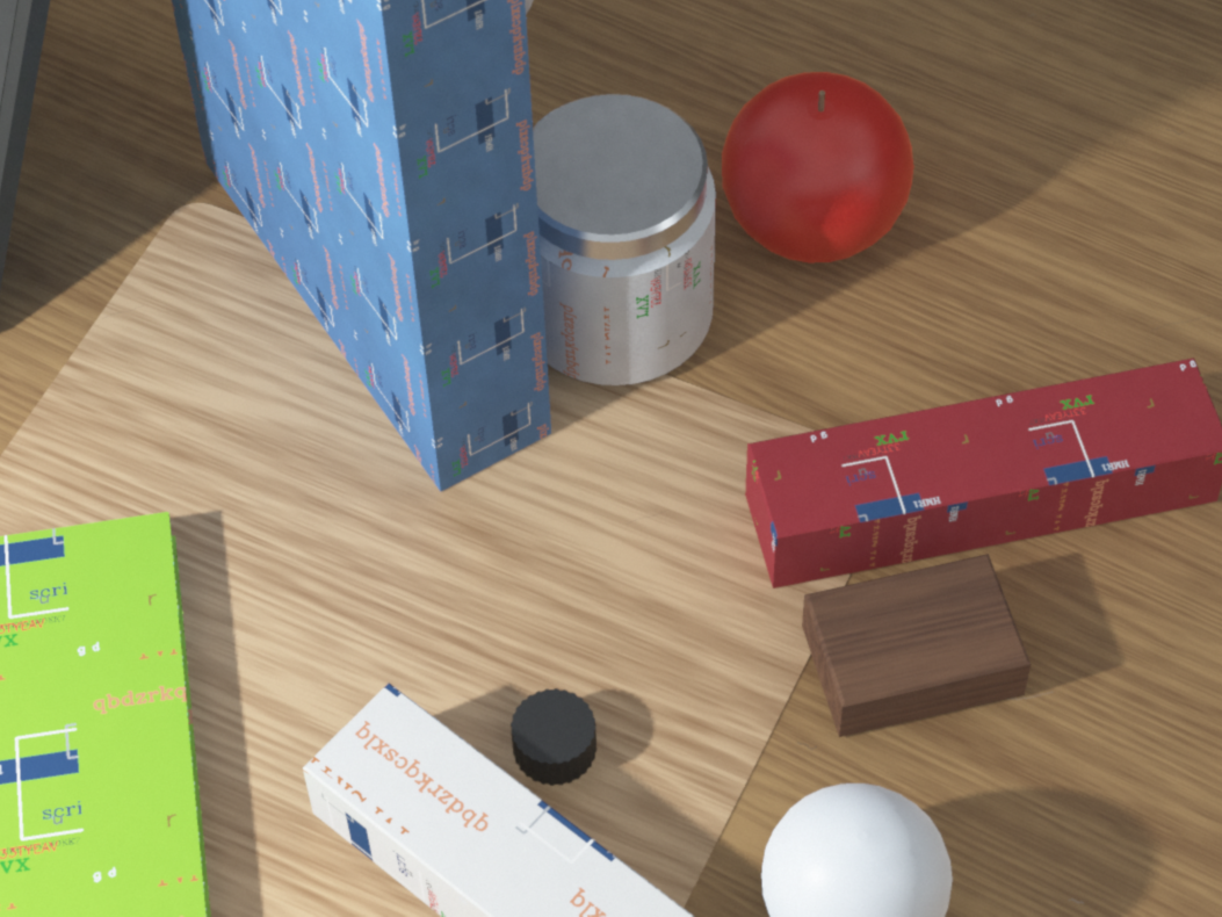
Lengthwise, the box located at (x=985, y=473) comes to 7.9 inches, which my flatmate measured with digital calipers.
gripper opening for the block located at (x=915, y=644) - 3.2 inches.
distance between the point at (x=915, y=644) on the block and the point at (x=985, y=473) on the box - 3.3 inches.
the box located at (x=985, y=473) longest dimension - 7.9 inches.
